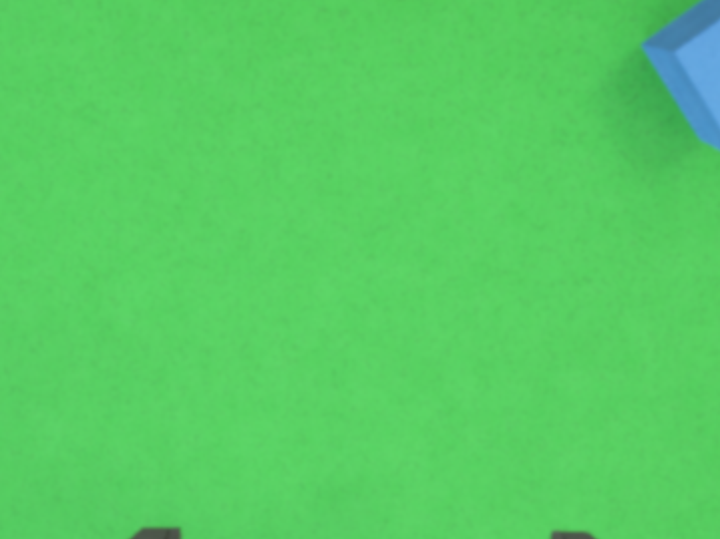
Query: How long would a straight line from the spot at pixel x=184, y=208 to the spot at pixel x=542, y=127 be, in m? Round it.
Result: 0.11 m
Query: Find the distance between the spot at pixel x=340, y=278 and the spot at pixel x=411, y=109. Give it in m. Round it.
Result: 0.05 m
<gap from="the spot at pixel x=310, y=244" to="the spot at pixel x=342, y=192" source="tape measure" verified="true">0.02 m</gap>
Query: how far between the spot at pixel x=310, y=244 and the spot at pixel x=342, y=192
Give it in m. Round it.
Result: 0.02 m
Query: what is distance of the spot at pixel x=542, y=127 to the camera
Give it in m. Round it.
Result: 0.25 m
